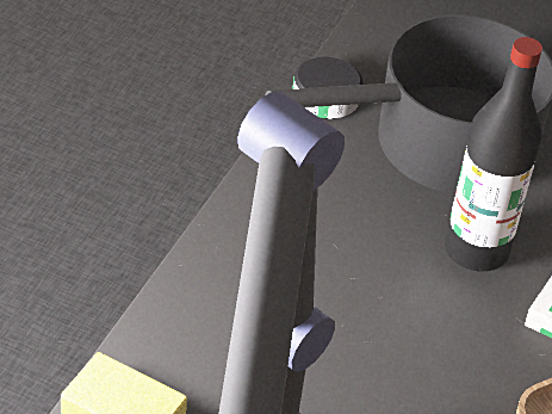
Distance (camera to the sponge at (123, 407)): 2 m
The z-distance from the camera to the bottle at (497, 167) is 2.1 m.
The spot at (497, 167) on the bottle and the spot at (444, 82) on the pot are 0.4 m apart.
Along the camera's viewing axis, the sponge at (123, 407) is 2 m out.
